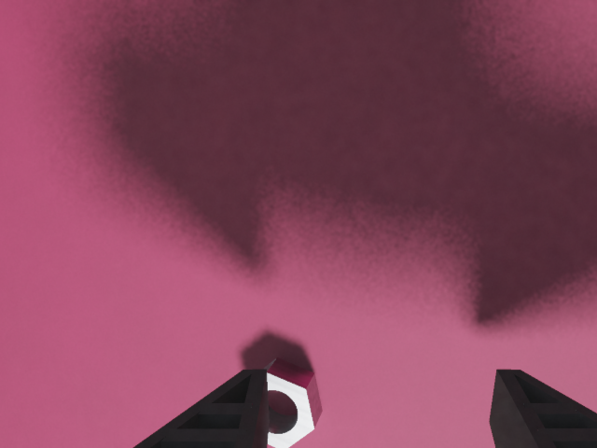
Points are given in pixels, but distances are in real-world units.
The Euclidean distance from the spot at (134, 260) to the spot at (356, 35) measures 7 cm.
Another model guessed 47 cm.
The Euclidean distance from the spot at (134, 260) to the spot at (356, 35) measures 7 cm.
